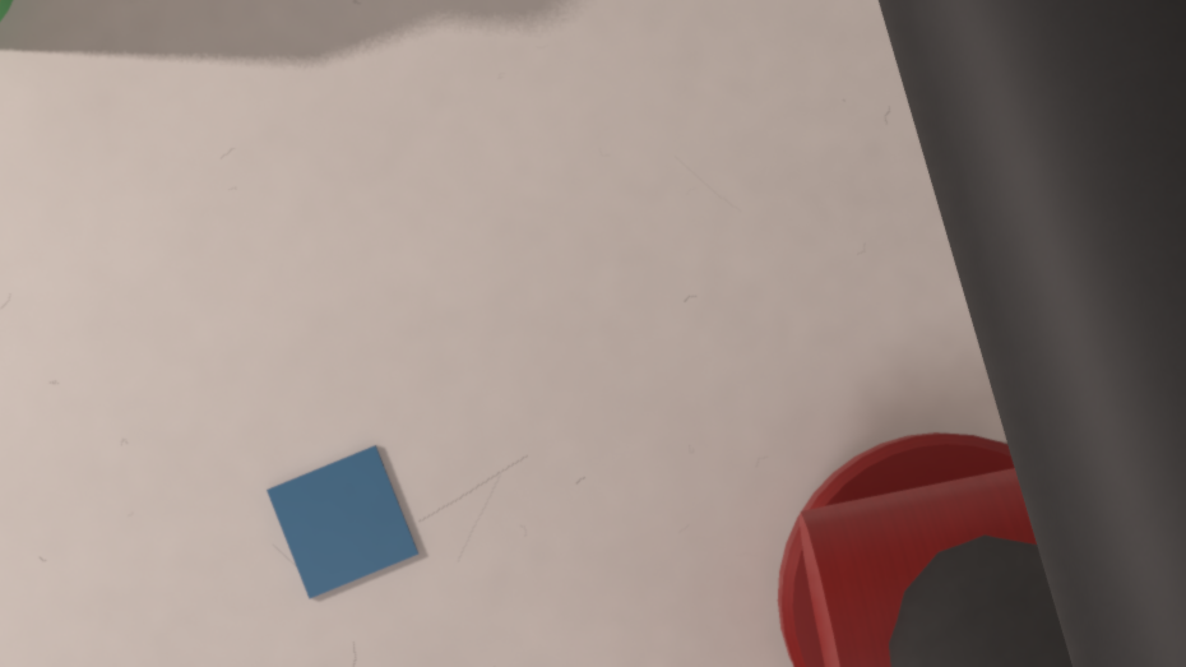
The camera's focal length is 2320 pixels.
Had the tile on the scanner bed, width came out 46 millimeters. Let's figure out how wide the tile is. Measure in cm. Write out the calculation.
Actual size ≈ 4.6 cm (given)
Answer: 4.6 cm
